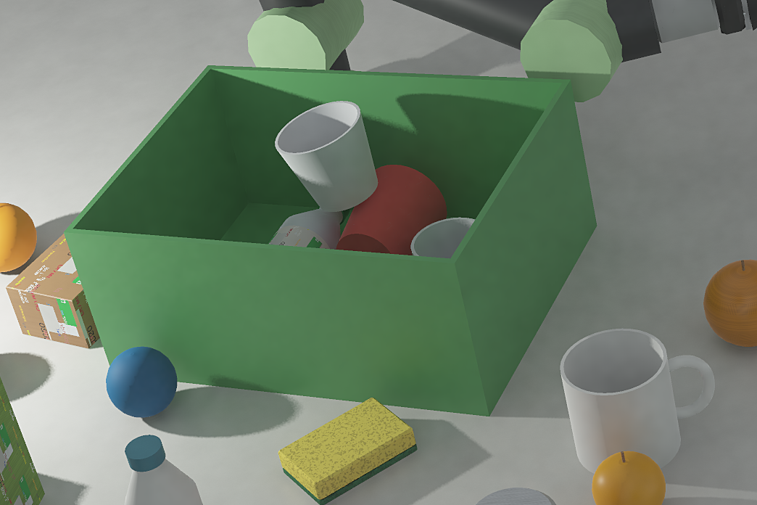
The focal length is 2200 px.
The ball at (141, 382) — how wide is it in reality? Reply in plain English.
I'd say 0.07 meters.

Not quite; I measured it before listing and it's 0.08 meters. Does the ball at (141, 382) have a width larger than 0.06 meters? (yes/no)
yes

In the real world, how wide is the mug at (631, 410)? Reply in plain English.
0.16 meters

